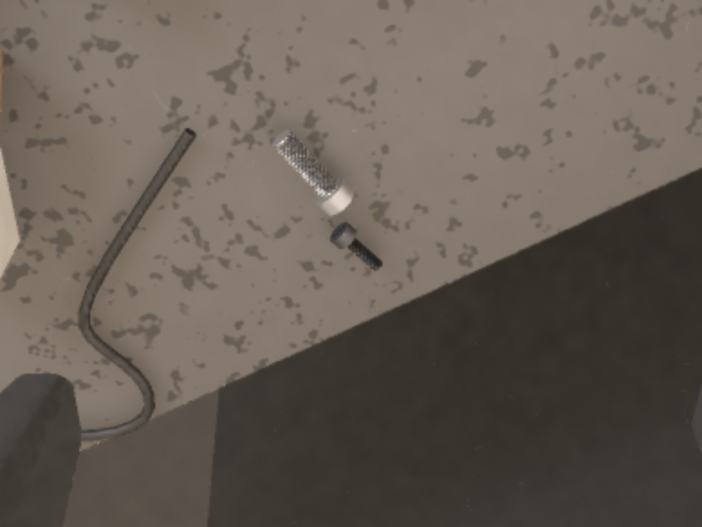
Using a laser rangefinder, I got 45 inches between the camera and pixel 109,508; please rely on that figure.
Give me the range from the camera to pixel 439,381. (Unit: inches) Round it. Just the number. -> 27
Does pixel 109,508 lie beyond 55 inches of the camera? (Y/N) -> N
